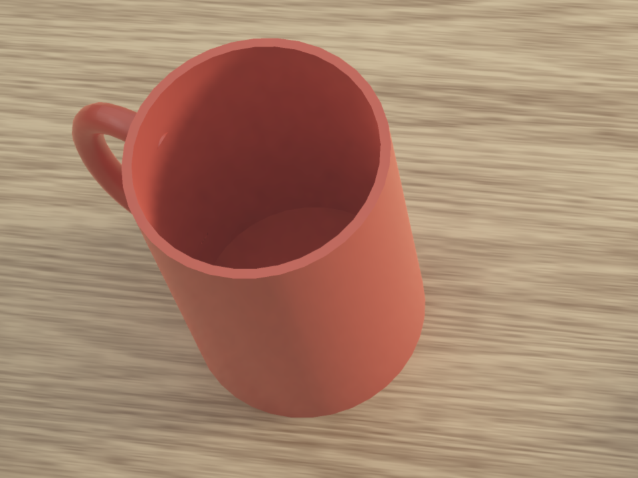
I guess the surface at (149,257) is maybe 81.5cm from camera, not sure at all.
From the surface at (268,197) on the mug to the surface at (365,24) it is 8.6cm.
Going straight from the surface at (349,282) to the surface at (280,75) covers 7.1cm.
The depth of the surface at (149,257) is 69.8cm.
